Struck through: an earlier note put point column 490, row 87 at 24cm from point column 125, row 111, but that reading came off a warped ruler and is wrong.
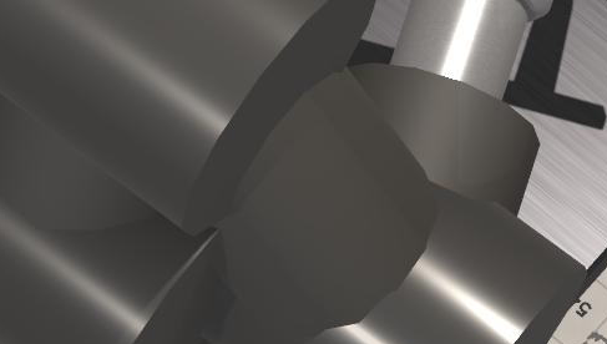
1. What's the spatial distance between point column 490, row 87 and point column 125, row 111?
Roughly 20.6cm in a straight line.
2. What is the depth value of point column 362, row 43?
About 127.9cm from the camera.
